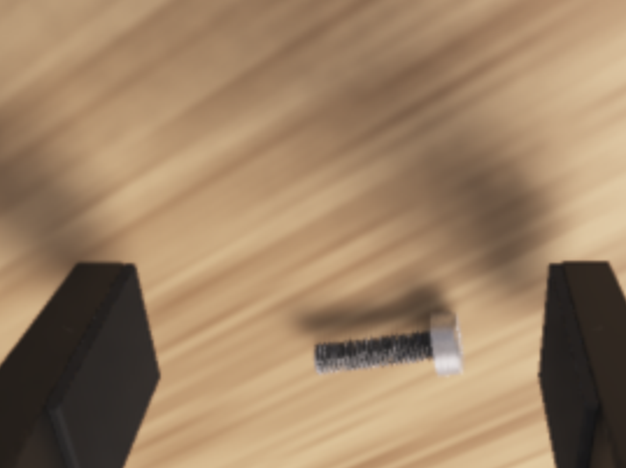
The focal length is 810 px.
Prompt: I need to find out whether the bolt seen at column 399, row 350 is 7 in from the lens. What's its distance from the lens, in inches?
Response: That's 5.6 in.

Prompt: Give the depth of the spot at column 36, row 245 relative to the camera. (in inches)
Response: 5.9 in, roughly.

